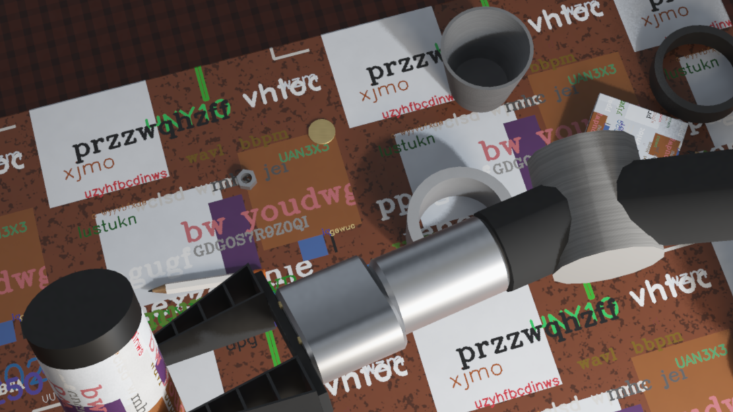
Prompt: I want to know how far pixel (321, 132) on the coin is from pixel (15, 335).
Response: around 32.9 cm

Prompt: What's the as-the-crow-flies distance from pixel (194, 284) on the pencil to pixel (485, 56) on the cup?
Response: around 34.8 cm

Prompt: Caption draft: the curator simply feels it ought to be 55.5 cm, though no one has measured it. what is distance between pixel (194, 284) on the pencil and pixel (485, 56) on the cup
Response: around 34.8 cm

